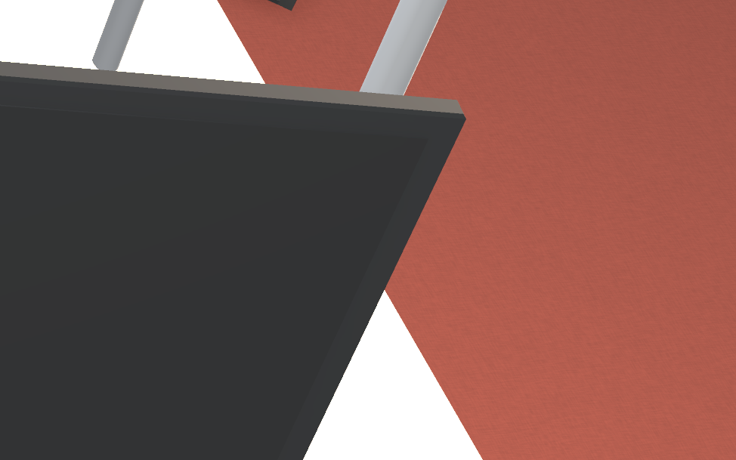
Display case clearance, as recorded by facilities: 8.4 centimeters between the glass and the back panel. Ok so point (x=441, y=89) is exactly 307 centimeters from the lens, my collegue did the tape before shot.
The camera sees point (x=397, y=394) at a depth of 136.8 centimeters.
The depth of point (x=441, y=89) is 307 centimeters.
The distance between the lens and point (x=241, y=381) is 83.9 centimeters.
